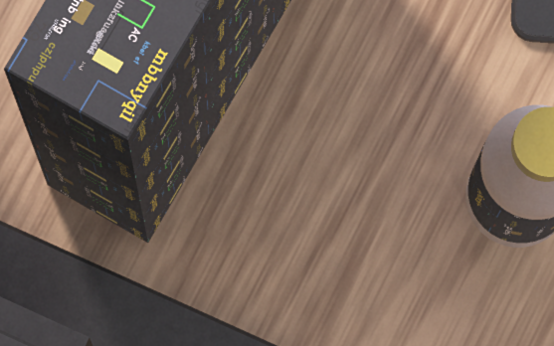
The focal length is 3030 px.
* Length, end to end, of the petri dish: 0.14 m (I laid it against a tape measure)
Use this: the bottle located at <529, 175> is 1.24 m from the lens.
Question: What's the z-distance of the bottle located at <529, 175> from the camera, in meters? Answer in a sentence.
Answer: It's 1.24 m.

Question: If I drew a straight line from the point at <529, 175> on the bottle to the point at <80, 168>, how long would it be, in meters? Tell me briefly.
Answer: 0.18 m

